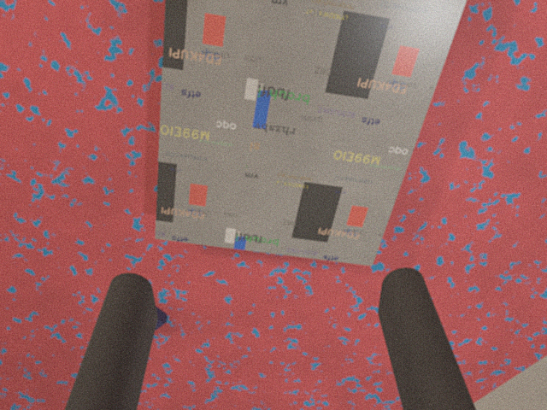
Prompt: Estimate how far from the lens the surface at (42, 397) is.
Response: Around 21.1 inches

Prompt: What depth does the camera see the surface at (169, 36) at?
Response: Around 11.8 inches

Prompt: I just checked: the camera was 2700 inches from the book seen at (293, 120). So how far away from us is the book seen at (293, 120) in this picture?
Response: That 2700 inches doesn't fit this picture. I'd estimate 13 inches.

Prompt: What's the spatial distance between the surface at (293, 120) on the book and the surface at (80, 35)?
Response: Around 5.8 inches

